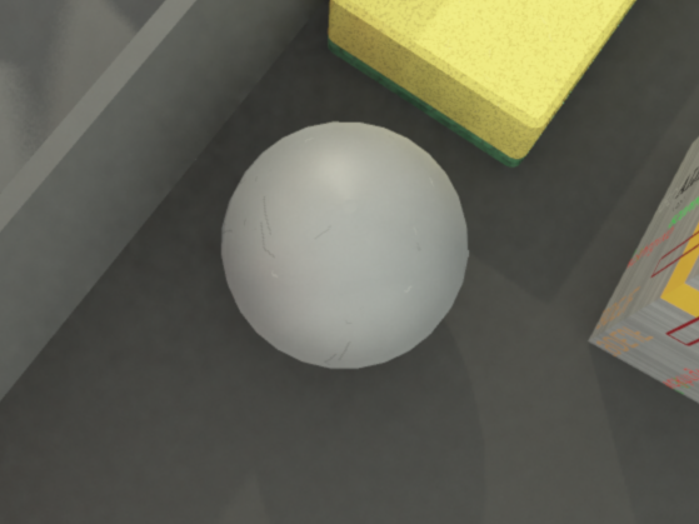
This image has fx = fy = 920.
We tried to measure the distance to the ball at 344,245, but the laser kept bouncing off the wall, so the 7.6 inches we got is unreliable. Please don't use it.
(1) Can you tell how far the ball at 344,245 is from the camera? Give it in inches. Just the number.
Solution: 8.6
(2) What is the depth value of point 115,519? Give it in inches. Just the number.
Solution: 10.3
